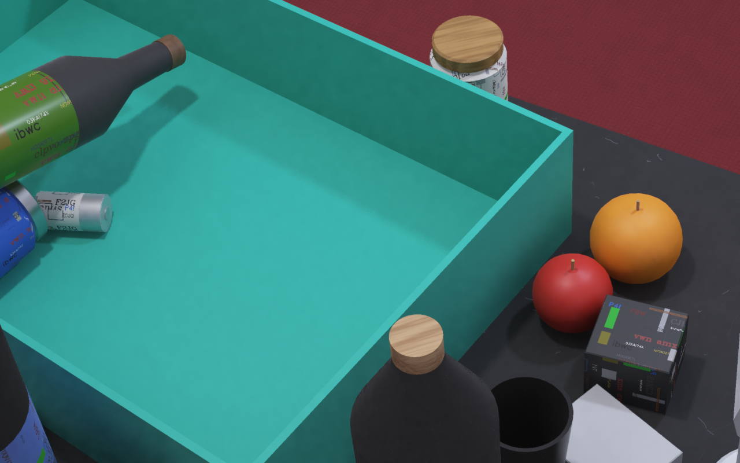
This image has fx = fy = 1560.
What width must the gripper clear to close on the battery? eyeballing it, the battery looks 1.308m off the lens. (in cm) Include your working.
Distance from the camera ≈ 134.9 cm
Opposite edges: (72, 230), (74, 193)
Apparent size = sqrt((74 - 72)^2 + (230 - 193)^2) = 37 px
Real size = distance from the camera * apparent size / focal length = 134.9 * 37 / 1560 = 3.2 cm
